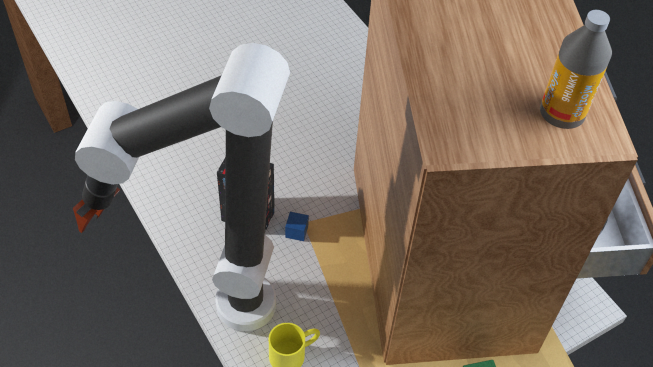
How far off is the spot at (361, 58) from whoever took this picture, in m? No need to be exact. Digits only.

2.2

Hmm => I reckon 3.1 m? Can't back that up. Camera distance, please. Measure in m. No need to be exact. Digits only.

2.2

